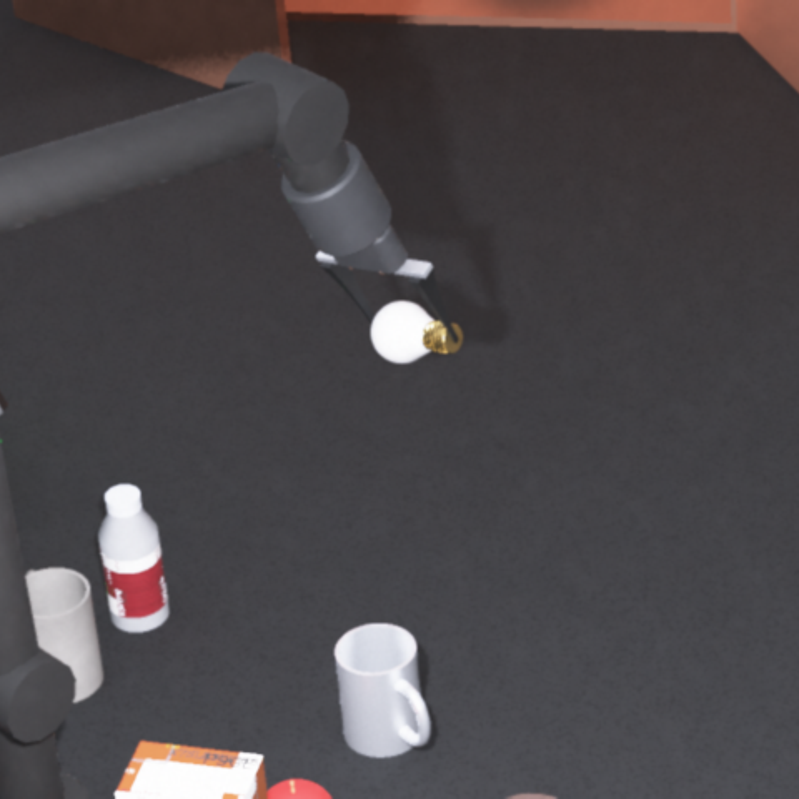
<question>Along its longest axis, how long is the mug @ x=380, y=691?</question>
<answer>around 0.11 m</answer>
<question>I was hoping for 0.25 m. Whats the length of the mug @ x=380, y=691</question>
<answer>around 0.11 m</answer>
